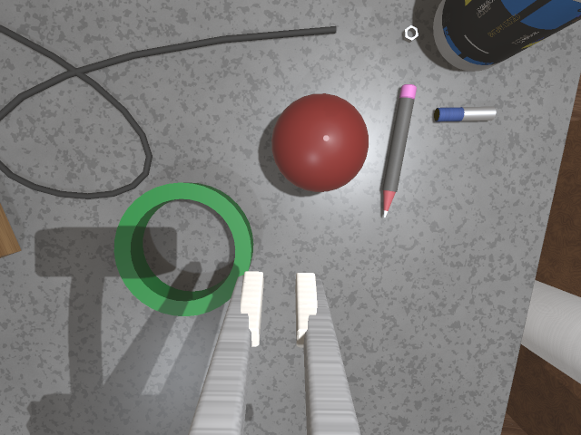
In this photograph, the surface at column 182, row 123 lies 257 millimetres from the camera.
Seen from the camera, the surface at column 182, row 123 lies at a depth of 257 millimetres.
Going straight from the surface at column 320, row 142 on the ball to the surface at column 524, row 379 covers 702 millimetres.
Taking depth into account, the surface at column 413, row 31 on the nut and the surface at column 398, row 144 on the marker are 82 millimetres apart.
